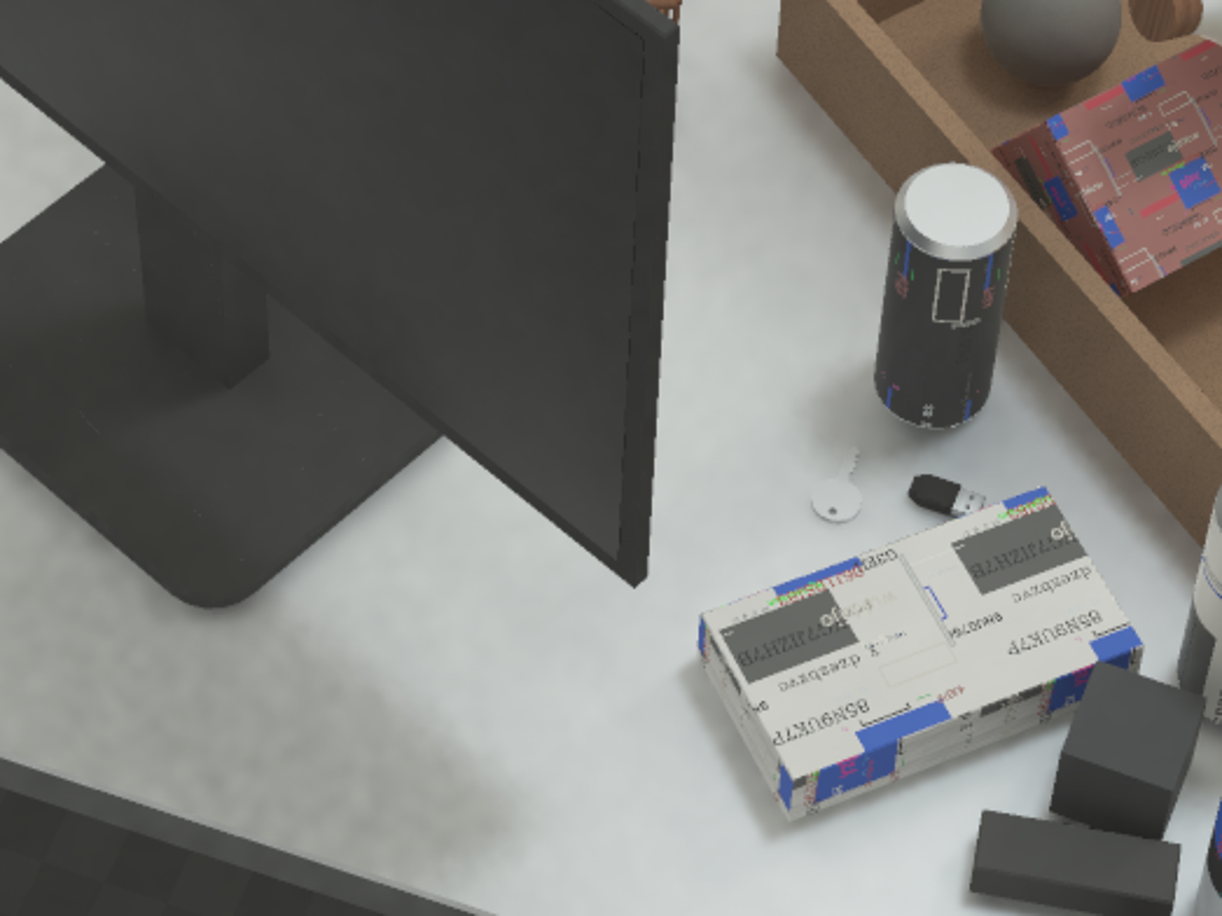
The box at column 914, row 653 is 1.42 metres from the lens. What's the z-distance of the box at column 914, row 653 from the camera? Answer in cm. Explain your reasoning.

Depth ≈ 142.0 cm (from the question)
No estimate is needed, so the answer is 142.0 cm.
